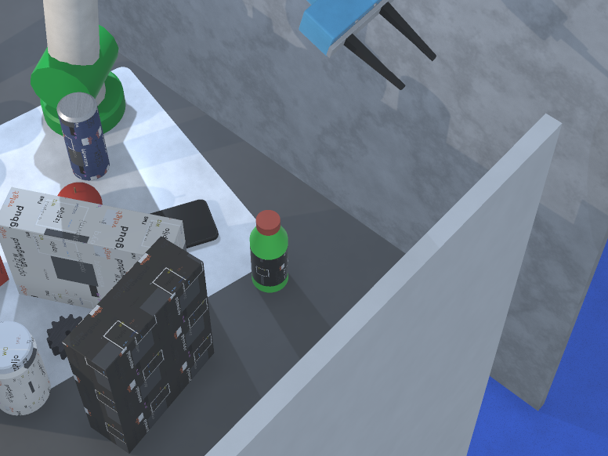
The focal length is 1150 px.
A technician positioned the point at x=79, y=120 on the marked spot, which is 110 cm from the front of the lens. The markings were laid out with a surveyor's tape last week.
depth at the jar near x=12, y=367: 95.9 cm
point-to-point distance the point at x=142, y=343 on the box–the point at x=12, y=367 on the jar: 12.5 cm
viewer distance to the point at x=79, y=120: 110 cm
